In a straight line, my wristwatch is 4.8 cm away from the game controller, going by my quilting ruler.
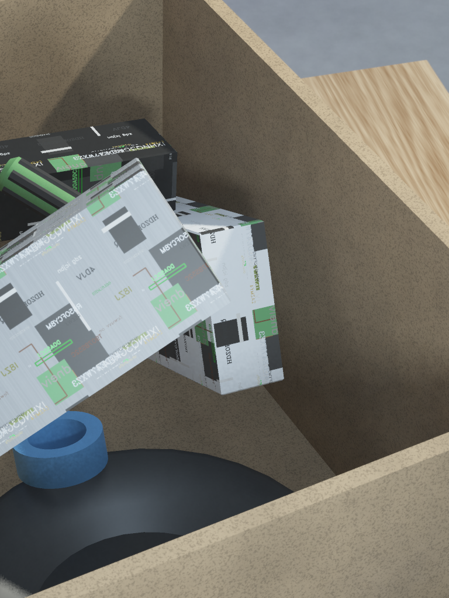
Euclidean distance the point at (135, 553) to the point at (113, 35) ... 28.9 cm
